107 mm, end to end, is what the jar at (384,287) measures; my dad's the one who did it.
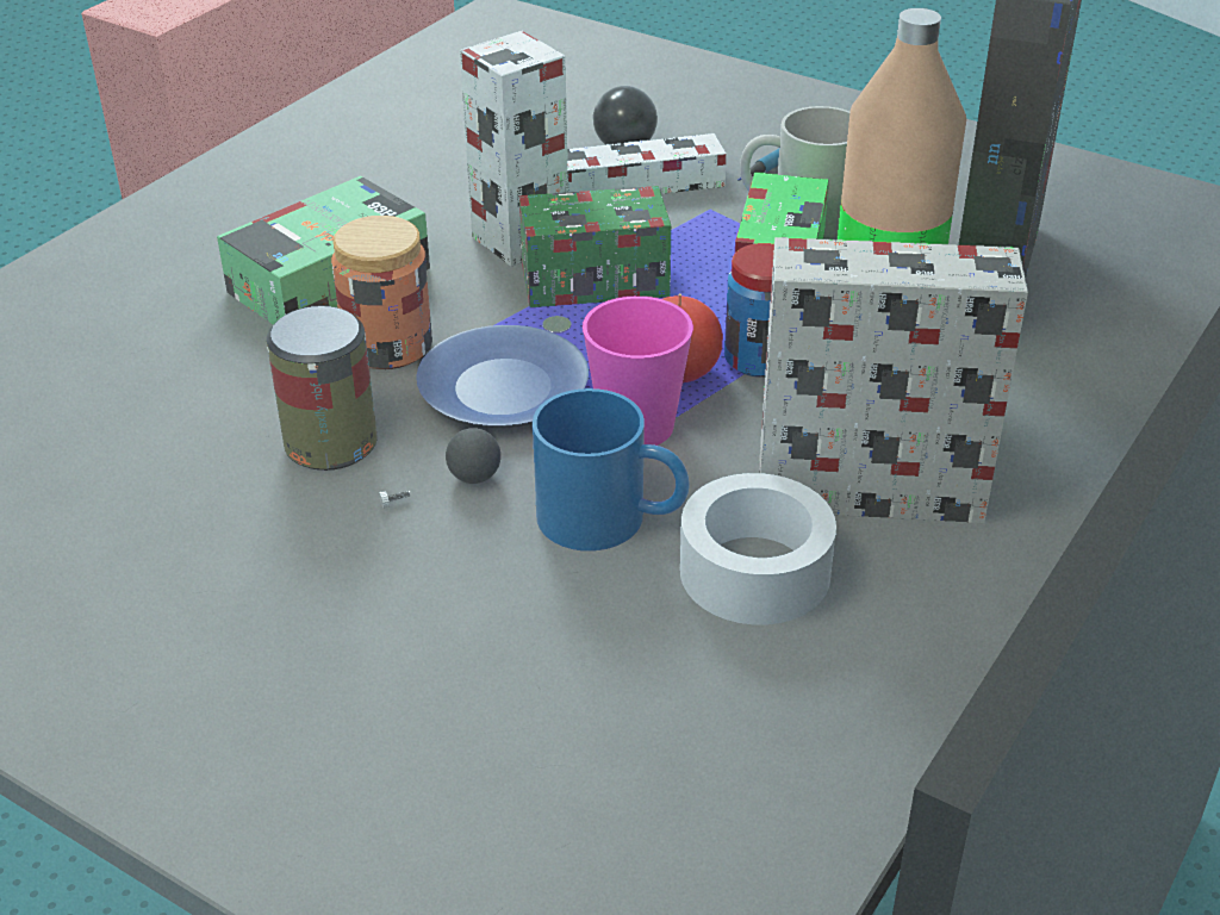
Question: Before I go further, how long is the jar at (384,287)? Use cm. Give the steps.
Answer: Actual span = 10.7 cm (given)
Answer: 10.7 cm
